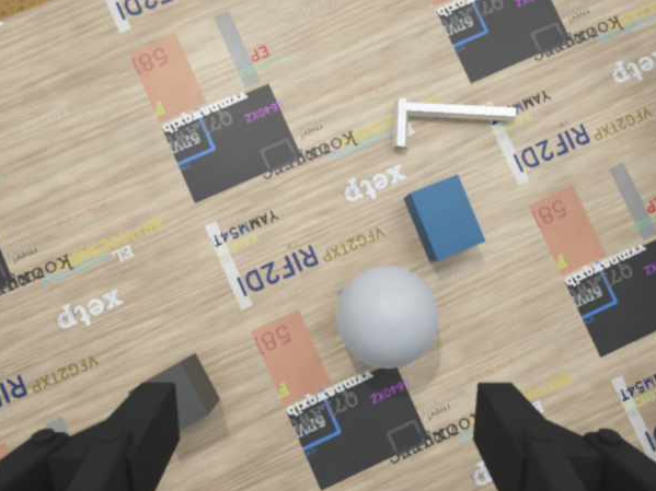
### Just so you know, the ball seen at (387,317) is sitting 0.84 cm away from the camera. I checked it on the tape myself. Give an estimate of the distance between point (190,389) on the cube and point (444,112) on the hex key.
~23.4 cm

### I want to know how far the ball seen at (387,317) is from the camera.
I think there's been a mix-up: it looks like 24.9 cm, not 0.84 cm.

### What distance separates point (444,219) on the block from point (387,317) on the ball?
~8 cm

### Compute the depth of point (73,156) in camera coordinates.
~30.8 cm

